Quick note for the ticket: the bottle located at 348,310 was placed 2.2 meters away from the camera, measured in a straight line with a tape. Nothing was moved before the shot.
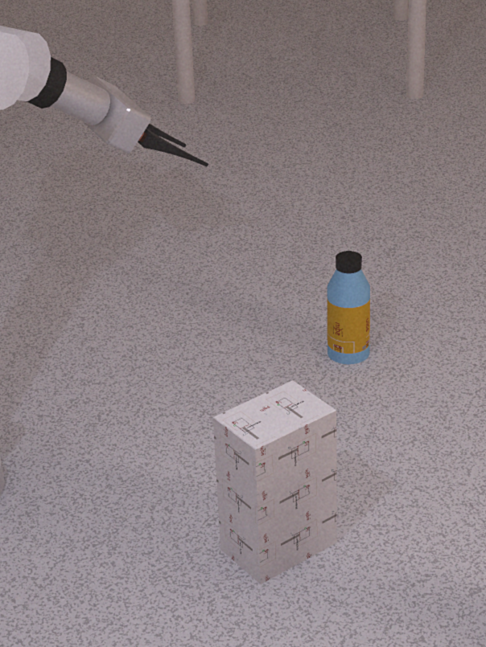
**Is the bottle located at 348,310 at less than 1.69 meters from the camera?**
No.

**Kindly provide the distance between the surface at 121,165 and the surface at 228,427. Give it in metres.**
Approximately 1.29 meters.

